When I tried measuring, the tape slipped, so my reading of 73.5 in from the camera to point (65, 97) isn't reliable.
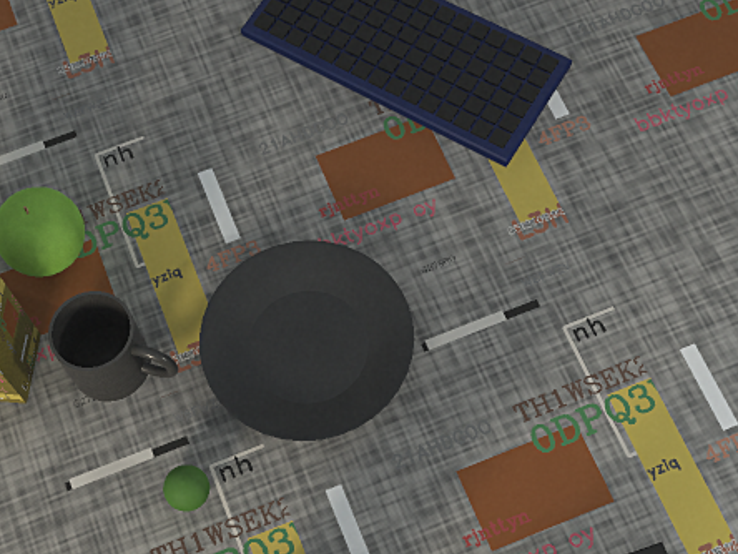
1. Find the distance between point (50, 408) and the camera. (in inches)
46.2 in.
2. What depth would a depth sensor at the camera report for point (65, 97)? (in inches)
51.5 in.
